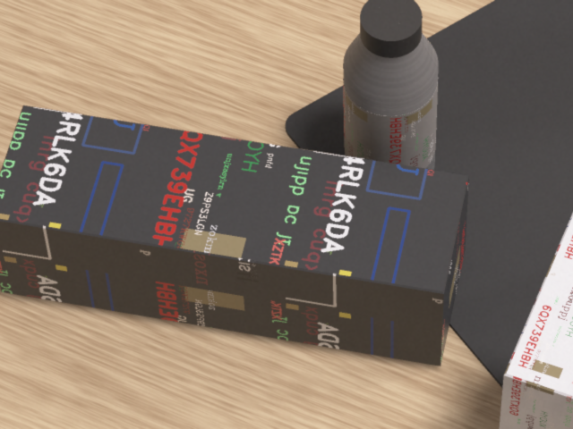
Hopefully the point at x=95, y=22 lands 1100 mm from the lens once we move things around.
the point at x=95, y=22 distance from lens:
1345 mm
